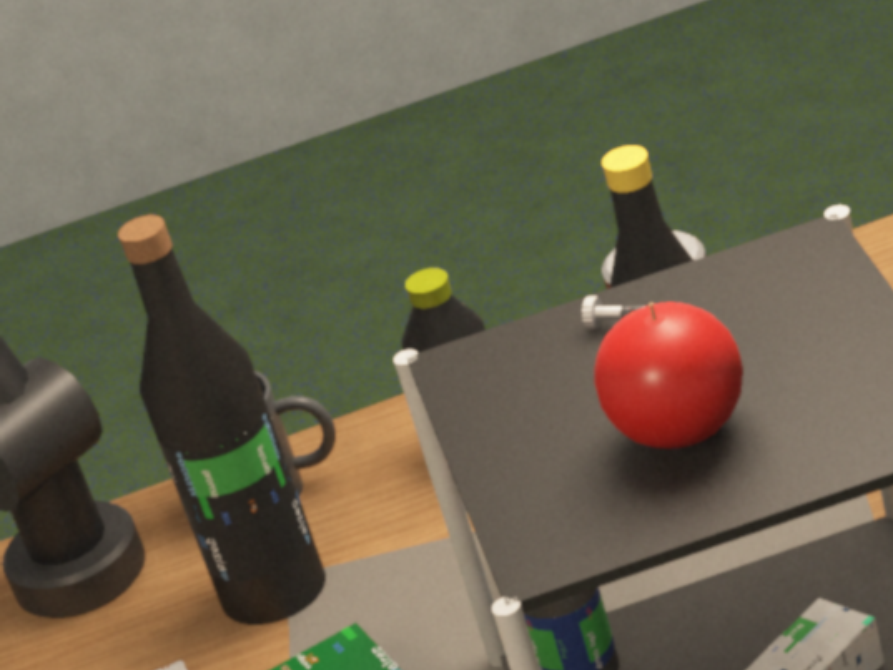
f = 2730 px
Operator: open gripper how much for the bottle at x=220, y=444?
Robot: ~0.07 metres.
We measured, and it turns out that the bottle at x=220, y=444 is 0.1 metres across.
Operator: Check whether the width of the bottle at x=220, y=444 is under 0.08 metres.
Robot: No.
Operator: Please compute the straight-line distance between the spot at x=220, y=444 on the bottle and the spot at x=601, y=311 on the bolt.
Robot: ~0.42 metres.
